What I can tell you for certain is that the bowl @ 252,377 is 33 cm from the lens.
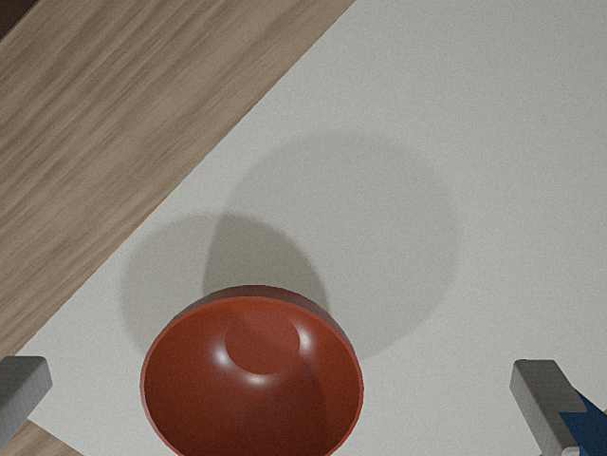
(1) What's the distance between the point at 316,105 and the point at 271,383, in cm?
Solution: 18.7 cm
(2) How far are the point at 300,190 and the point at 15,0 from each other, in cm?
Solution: It comes to 82.8 cm.
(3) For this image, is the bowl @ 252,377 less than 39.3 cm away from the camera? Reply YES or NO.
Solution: YES
